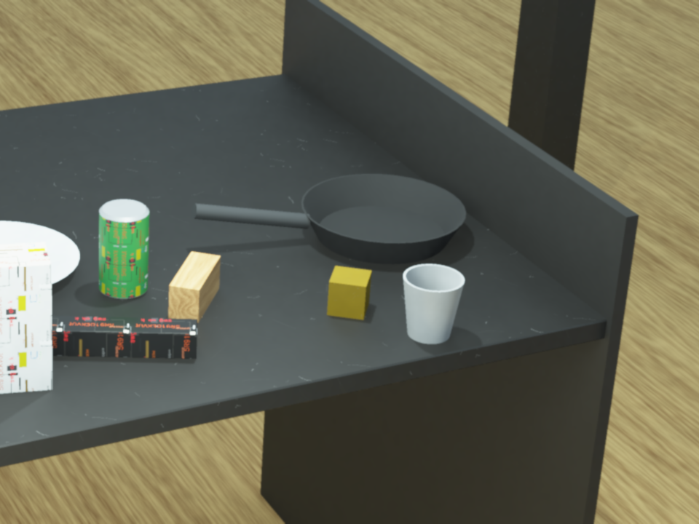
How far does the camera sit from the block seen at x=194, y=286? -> Looks like 2.46 m.
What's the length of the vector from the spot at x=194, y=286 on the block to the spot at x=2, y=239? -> Just about 0.34 m.
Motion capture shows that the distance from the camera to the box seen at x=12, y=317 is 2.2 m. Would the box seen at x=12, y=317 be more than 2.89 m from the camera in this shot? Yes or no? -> No.
